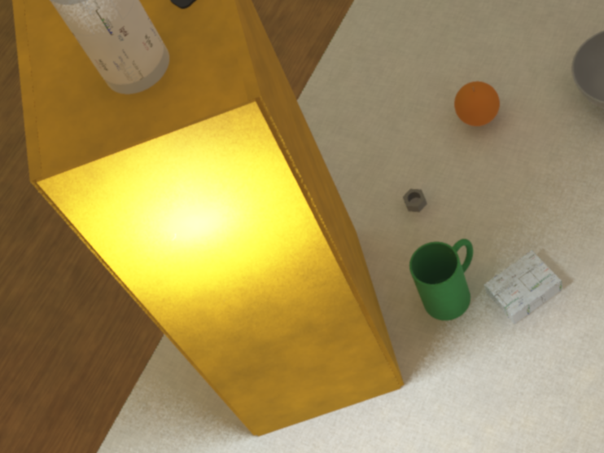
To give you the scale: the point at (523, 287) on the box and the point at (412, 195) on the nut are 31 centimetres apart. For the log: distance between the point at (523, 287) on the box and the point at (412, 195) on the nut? 31 centimetres.
